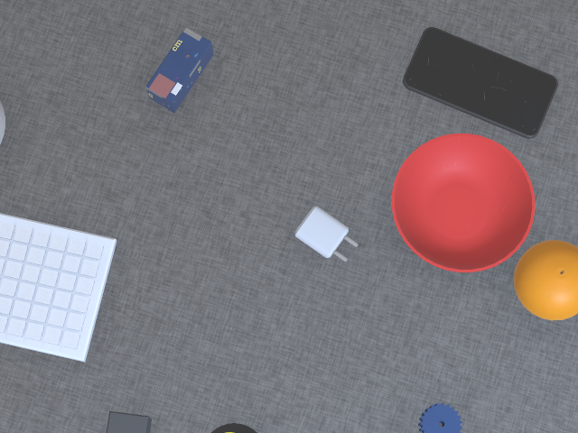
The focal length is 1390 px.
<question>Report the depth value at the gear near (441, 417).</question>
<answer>1.38 metres, roughly.</answer>
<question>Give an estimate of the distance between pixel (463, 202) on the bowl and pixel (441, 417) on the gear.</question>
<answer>Straight line: 0.23 metres.</answer>
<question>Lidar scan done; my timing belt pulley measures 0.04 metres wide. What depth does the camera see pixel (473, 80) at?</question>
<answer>I'd say 1.48 metres.</answer>
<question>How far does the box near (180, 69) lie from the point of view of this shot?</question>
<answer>1.45 metres, roughly.</answer>
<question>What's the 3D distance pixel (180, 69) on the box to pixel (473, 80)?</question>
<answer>About 0.31 metres.</answer>
